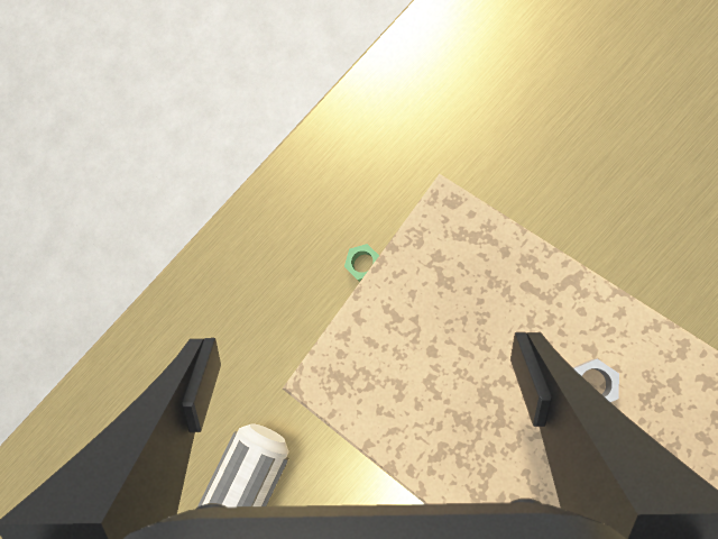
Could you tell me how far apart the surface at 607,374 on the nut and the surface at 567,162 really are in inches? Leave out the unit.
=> 4.6
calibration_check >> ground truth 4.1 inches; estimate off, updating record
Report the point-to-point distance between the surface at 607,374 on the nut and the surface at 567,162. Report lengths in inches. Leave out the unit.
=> 4.1
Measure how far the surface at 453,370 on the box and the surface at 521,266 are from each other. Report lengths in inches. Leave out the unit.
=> 1.1
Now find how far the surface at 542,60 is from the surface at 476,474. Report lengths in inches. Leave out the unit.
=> 6.1
